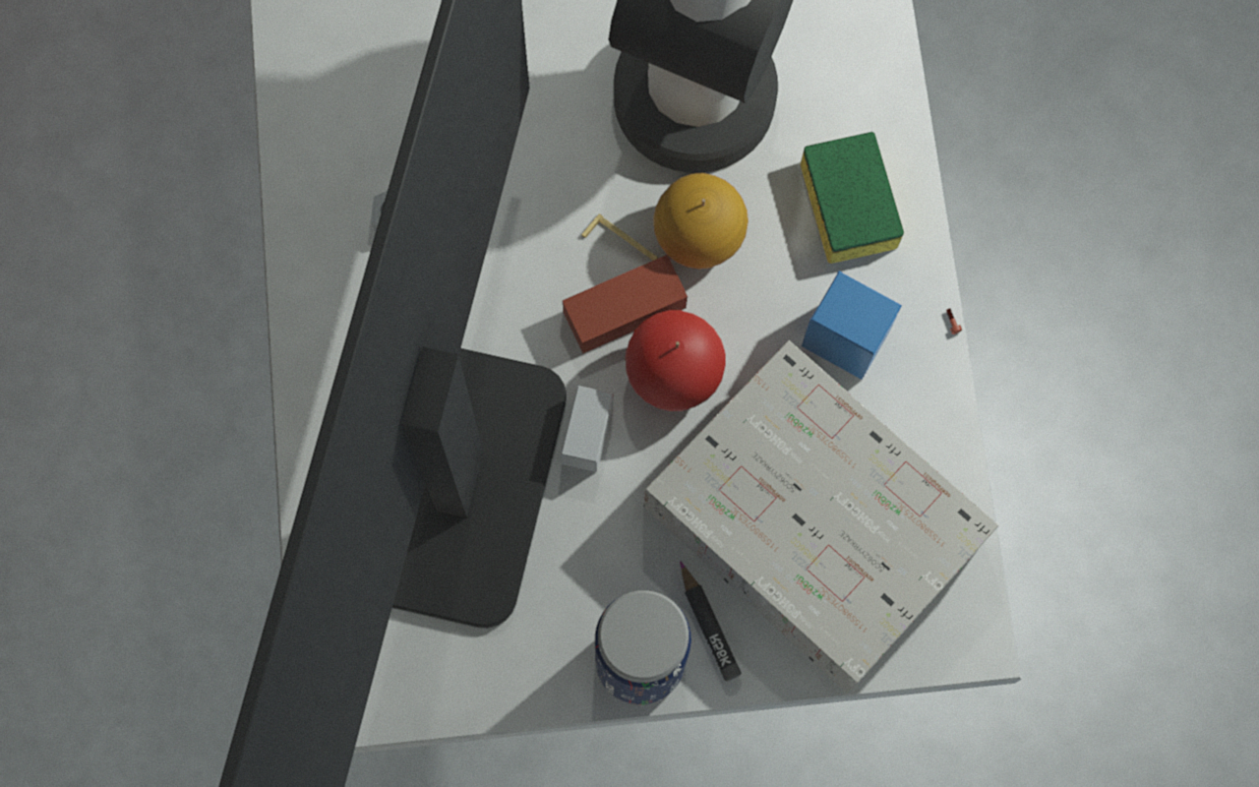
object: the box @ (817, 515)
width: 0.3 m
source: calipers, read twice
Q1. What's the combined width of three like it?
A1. 0.9 m

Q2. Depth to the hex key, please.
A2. 2.18 m

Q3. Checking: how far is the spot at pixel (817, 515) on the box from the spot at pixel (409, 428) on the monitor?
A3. 0.5 m

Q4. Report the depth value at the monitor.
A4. 1.73 m

